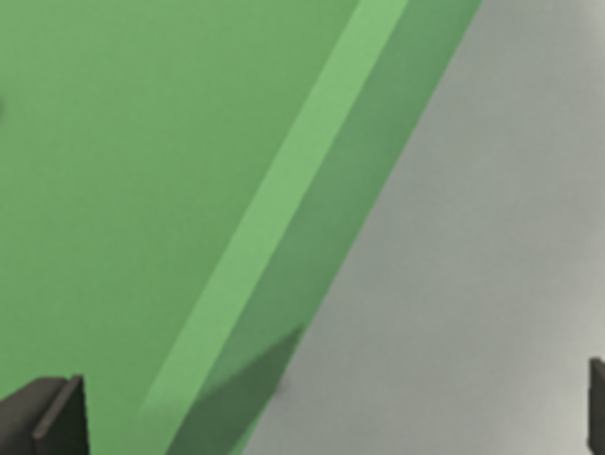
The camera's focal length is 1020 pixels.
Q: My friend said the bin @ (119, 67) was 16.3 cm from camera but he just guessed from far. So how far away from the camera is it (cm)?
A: 20 cm.
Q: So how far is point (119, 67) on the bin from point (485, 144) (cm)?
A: 7.3 cm.
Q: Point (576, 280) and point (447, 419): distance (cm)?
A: 3.5 cm.
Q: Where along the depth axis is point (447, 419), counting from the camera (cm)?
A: 18.6 cm.
